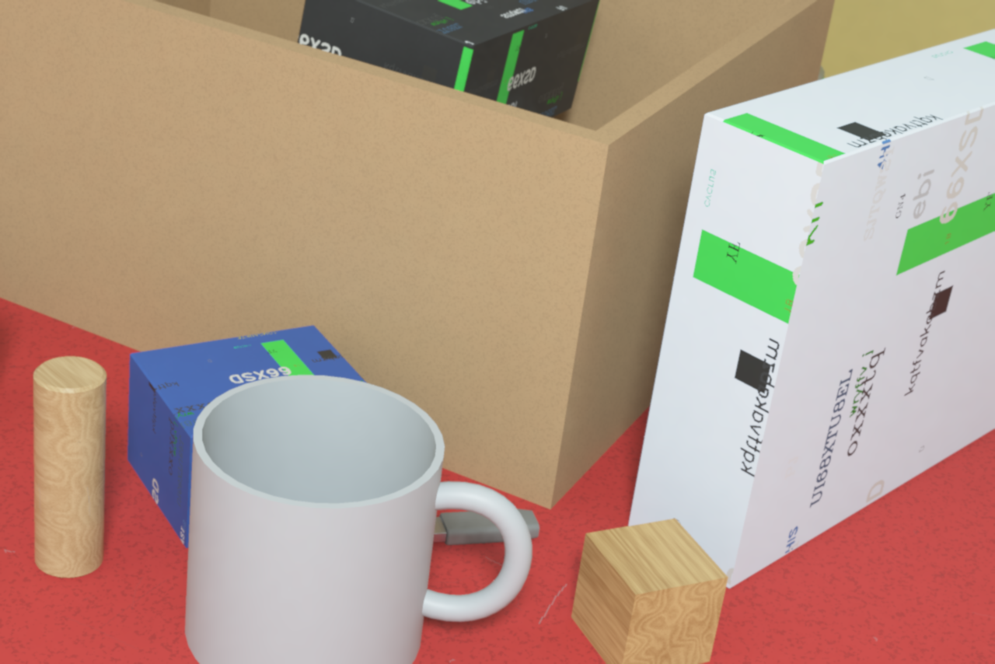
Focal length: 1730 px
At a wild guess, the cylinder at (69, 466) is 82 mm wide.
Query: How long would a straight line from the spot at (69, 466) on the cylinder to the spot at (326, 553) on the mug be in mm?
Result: About 117 mm, straight-line.
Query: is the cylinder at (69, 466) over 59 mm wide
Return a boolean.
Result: False
